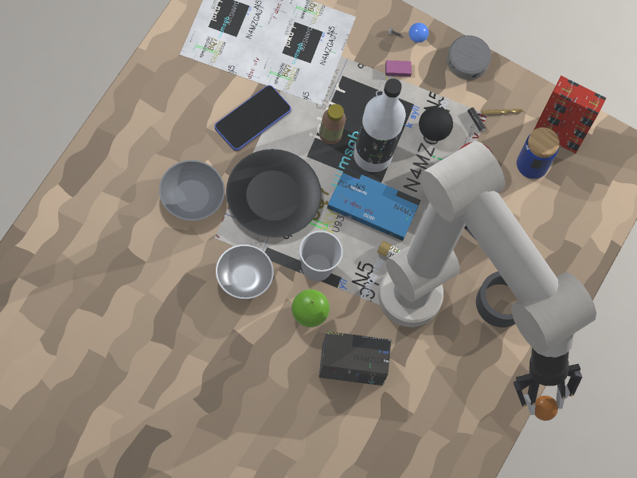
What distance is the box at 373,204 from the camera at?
3.3 m.
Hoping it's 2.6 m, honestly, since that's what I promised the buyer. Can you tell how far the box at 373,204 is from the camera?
3.3 m.
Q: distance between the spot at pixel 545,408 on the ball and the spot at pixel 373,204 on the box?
0.59 m.
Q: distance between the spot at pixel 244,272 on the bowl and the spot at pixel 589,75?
1.39 m.
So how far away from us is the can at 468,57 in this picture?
3.42 m.
